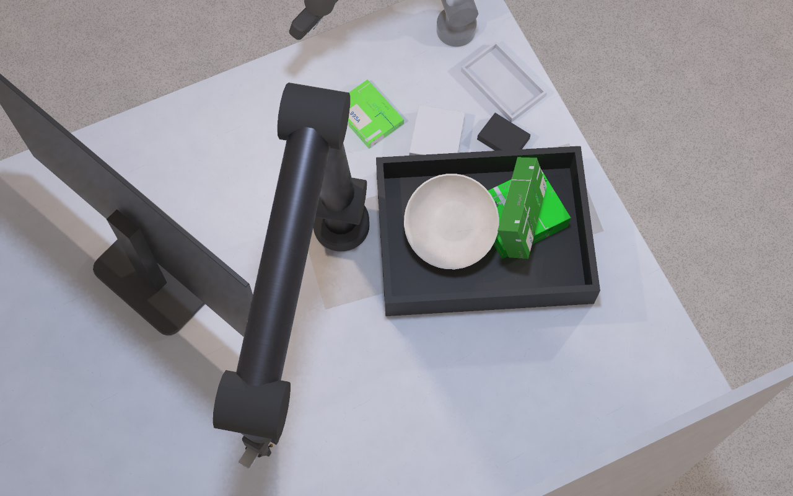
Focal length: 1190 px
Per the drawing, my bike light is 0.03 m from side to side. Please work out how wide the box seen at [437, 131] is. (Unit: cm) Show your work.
Depth ≈ 238.2 cm
Endpoints: (414, 130), (460, 137)
Apparent size = √((460 - 414)² + (137 - 130)²) = 47 px
Actual size = depth × apparent size / focal length = 238.2 × 47 / 1190 = 9.4 cm
